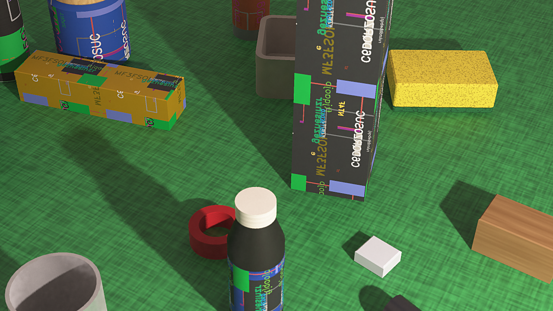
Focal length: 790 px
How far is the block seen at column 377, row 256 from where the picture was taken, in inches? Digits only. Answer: 26.7
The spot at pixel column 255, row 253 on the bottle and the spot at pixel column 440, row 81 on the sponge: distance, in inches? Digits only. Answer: 14.5
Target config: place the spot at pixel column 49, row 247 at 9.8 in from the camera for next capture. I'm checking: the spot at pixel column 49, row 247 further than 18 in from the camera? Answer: Yes.
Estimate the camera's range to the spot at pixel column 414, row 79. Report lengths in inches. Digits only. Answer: 33.5
